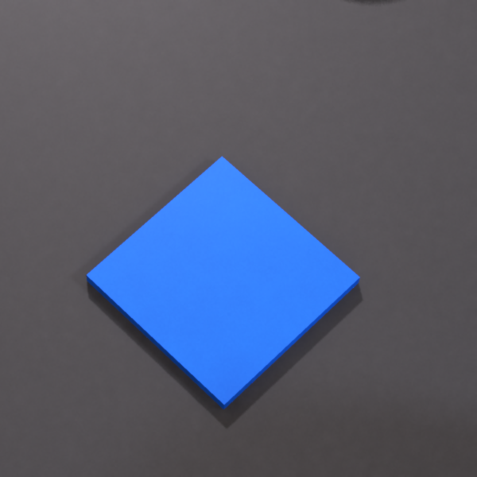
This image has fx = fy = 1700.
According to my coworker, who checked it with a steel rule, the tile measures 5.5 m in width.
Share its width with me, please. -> That 5.5 m doesn't fit this picture. I'd estimate 5.5cm.
